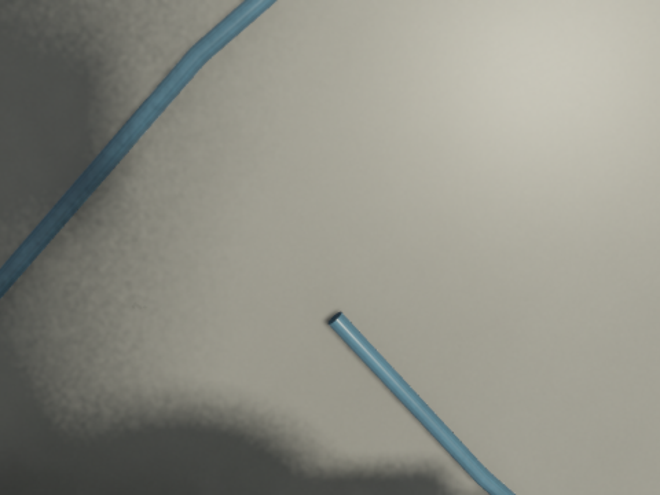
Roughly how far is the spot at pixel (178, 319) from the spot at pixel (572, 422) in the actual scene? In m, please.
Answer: 0.089 m
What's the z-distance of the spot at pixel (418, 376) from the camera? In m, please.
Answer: 0.14 m
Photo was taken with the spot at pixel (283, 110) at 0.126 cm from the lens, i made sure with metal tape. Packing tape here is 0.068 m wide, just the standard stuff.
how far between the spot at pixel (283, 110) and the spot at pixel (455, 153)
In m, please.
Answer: 0.035 m
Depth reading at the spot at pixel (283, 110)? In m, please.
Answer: 0.126 cm can't be right. It looks like about 0.126 m.
